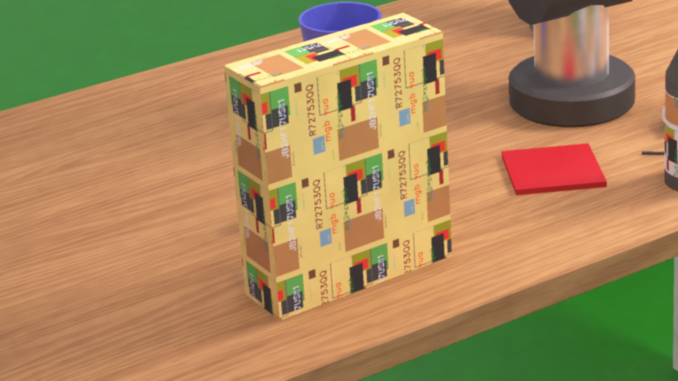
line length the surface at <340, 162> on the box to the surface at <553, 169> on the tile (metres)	0.32
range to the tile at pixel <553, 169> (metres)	1.85
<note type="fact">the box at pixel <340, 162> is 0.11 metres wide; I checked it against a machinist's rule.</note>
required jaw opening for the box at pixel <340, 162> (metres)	0.11
